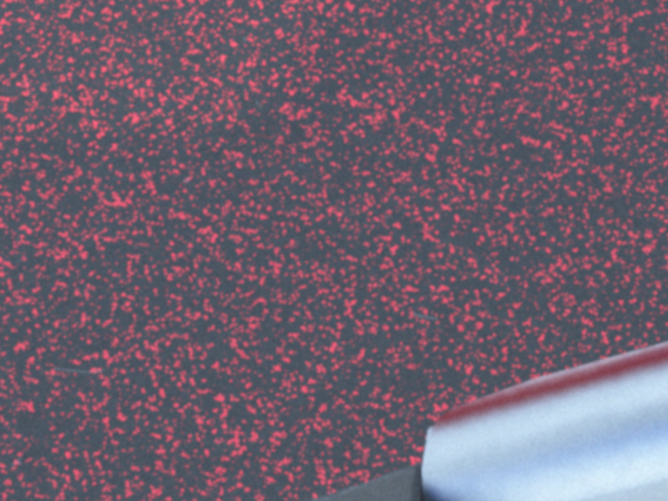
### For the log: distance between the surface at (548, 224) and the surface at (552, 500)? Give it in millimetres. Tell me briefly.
I get 1048mm.

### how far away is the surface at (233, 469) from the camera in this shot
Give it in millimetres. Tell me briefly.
Close to 1391mm.

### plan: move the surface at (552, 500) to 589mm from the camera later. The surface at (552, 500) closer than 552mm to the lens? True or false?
true

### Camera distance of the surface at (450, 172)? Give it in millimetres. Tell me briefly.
That's 1471mm.

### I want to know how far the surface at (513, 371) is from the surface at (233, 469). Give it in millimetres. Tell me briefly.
About 145mm.

